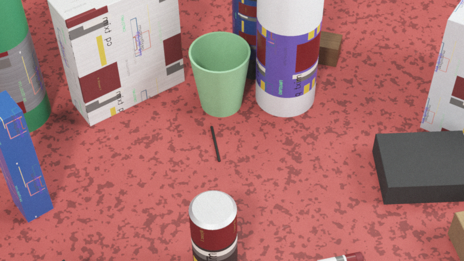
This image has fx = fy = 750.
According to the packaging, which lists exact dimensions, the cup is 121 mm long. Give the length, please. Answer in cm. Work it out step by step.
True size ≈ 12.1 cm (as stated)
There's nothing to calculate: the length is 12.1 cm.
